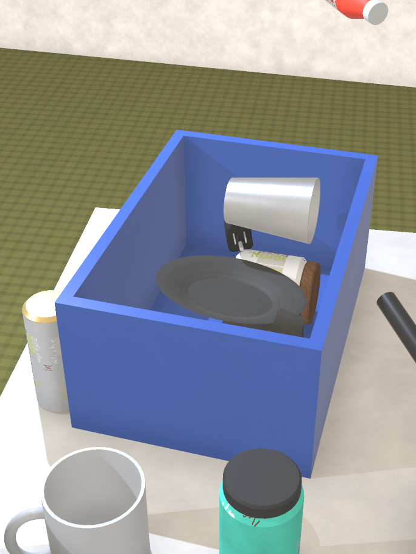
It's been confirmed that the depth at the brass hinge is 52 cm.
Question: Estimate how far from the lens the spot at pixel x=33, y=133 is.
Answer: ~289.5 cm.

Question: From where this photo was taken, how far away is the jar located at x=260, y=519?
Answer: ~69.4 cm.

